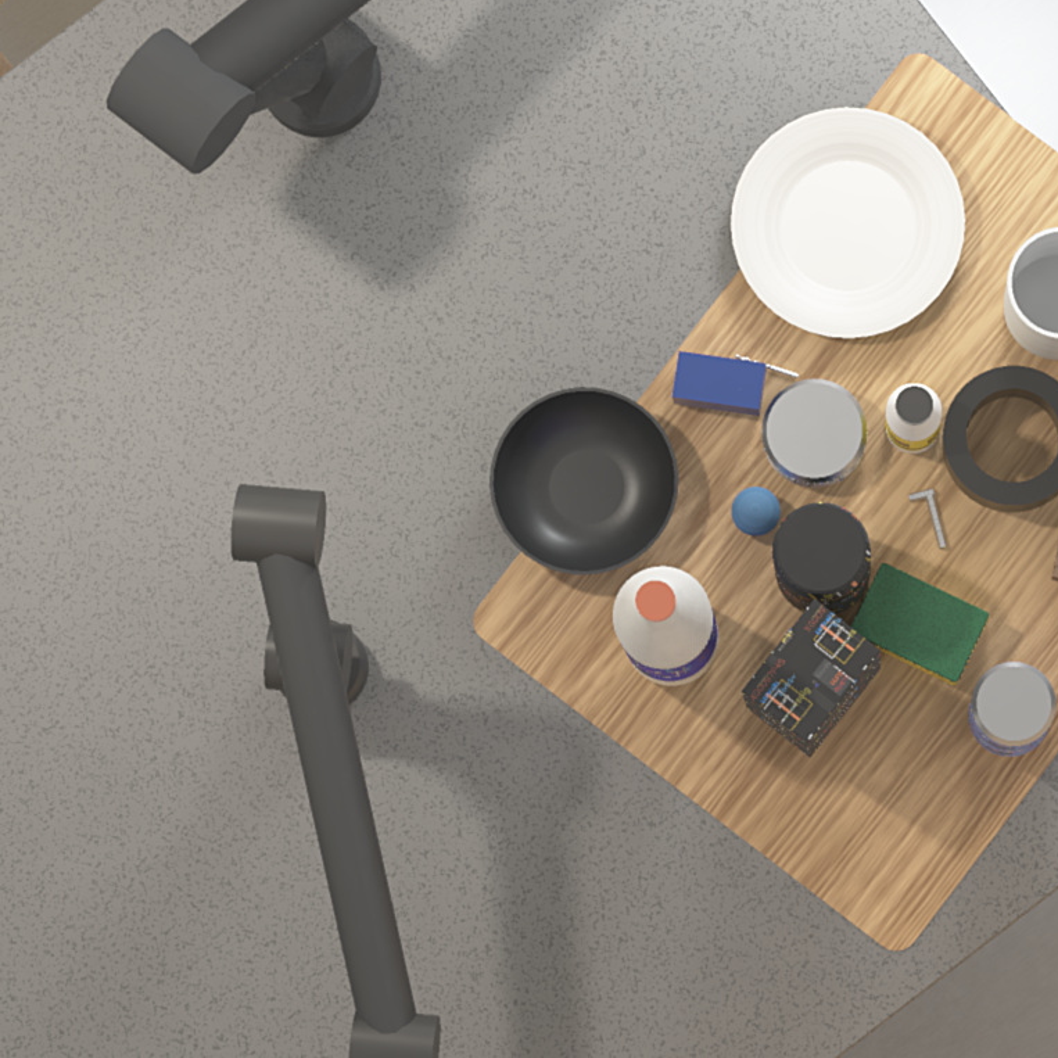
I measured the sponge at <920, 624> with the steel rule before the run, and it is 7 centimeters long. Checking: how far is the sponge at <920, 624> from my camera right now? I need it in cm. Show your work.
Physical size ≈ 7.0 cm (given)
Edges: (864, 597), (973, 650)
Apparent size = √((973 − 864)² + (650 − 597)²) = 121 px
Focal length ≈ 4700 px
Depth = focal length × physical size / apparent size = 4700 × 7.0 / 121 = 271.9 cm
